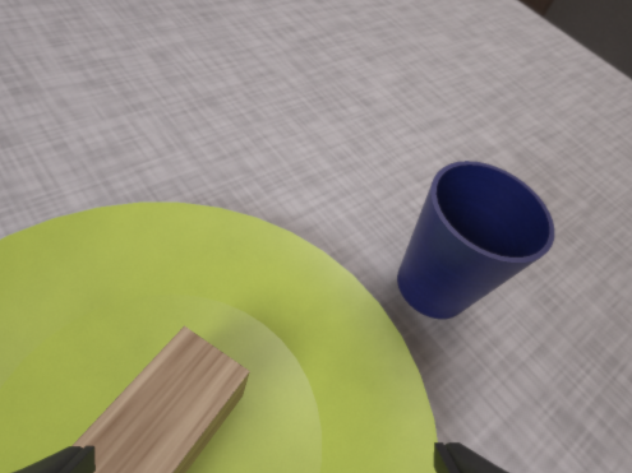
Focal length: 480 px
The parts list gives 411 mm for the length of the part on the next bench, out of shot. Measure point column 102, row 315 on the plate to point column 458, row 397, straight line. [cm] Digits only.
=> 20.1
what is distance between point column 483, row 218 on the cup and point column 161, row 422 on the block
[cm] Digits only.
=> 21.3
